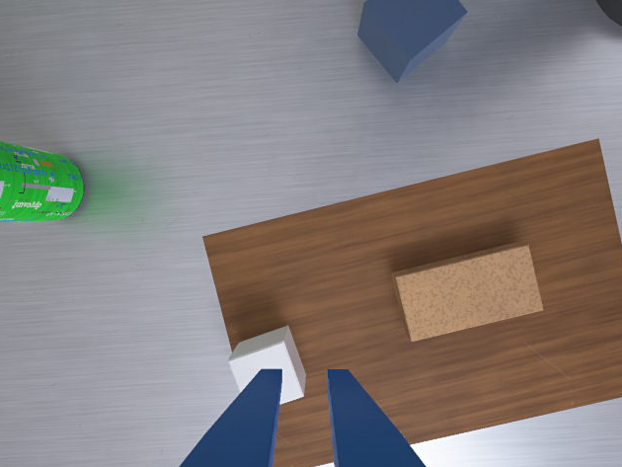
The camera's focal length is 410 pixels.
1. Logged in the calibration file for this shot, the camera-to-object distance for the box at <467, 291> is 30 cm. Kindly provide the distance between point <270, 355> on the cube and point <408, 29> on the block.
Around 23.8 cm.
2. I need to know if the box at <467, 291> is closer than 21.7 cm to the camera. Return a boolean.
False
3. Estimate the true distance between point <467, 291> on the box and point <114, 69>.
Around 31.9 cm.
